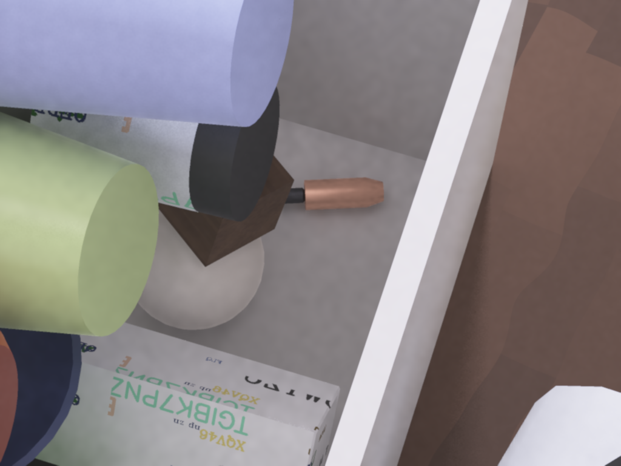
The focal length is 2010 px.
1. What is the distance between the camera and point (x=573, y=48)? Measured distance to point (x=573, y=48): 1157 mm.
1157 mm
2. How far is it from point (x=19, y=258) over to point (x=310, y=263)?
about 280 mm
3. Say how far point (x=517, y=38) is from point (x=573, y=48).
about 185 mm
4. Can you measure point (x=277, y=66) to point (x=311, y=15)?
about 160 mm
